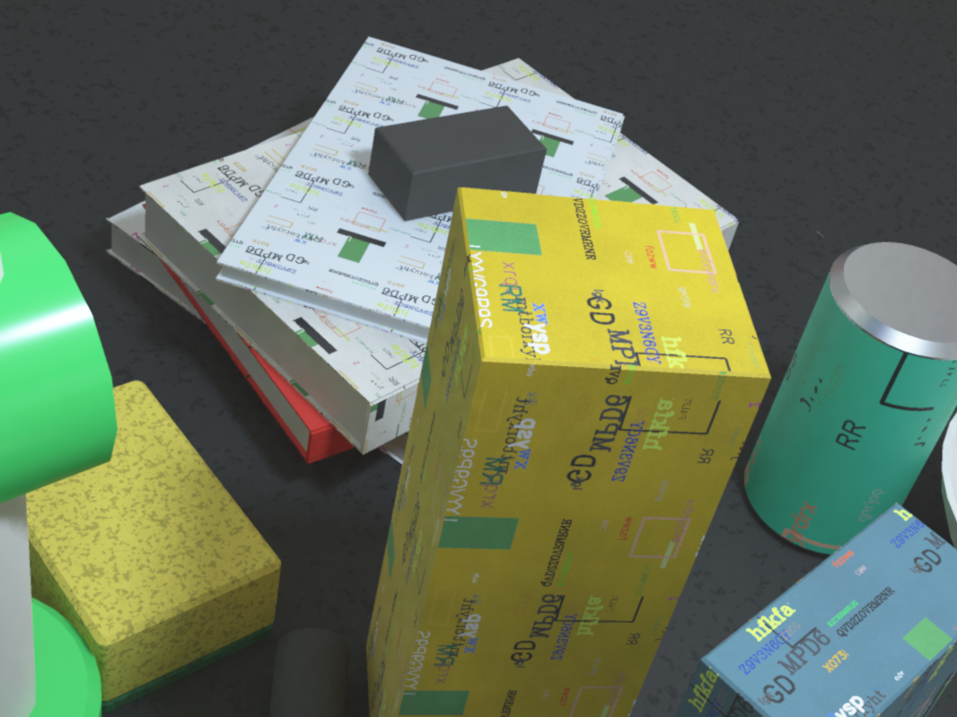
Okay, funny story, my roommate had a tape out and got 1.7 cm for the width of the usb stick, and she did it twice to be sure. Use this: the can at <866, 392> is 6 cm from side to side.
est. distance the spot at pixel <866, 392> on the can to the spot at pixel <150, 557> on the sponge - 25 cm
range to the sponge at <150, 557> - 46 cm
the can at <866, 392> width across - 6 cm
